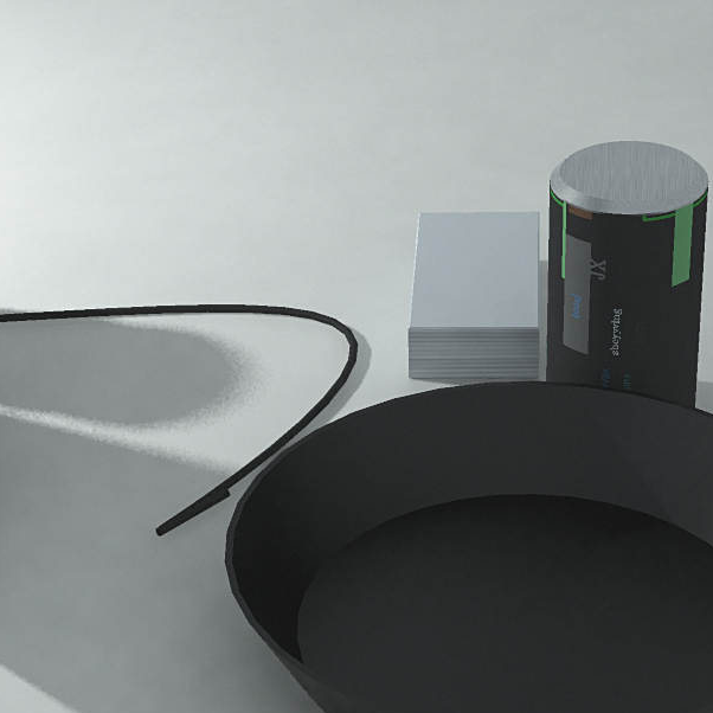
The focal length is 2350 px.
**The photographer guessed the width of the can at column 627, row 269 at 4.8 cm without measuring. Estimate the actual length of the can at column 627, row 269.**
10.8 cm

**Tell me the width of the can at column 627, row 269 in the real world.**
6.5 cm

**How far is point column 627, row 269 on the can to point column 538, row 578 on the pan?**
14 cm

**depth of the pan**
96.7 cm

